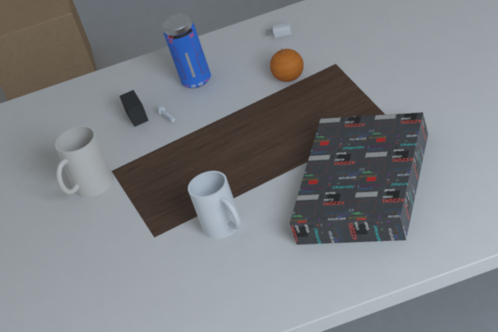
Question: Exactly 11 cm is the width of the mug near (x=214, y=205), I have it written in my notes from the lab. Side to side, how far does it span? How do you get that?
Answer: True size: about 11.0 cm (your figure)
So the width is 11.0 cm.
